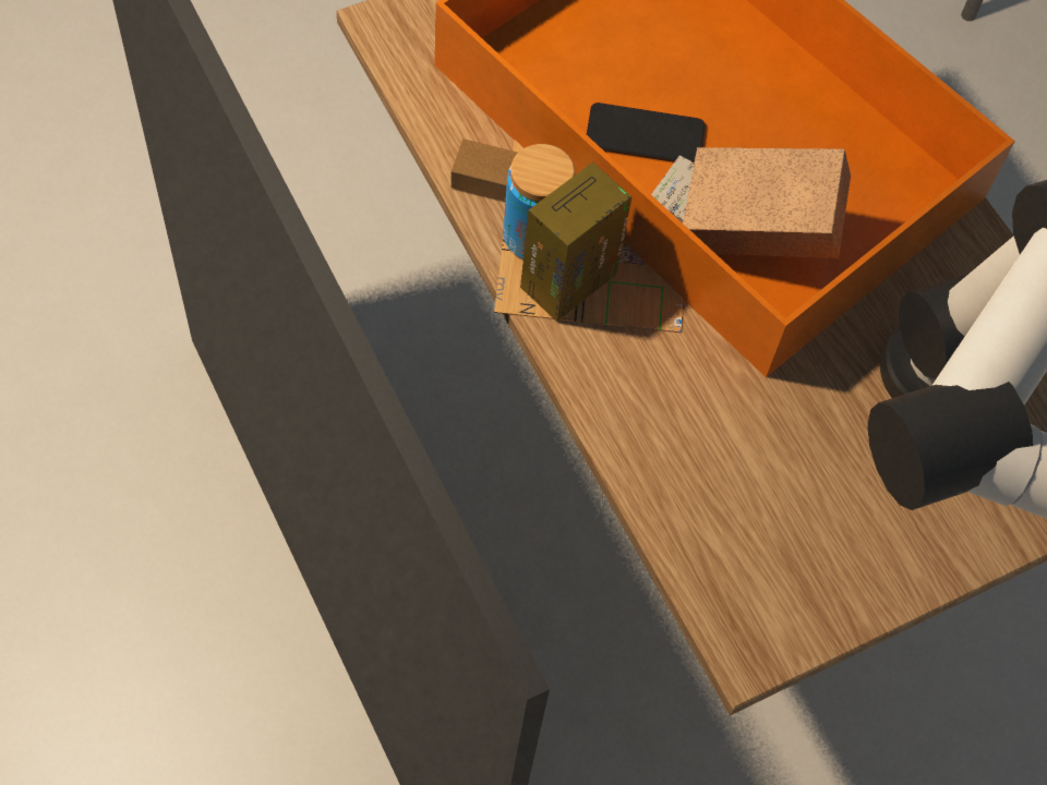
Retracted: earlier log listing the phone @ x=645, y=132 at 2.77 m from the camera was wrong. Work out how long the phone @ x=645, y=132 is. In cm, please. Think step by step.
Distance ≈ 211.9 cm
Edges: (588, 125), (703, 142)
Size in the image = sqrt((703 - 588)^2 + (142 - 125)^2) = 116 px
Focal length ≈ 1680 px
True size = distance * size in the image / focal length = 211.9 * 116 / 1680 = 14.6 cm
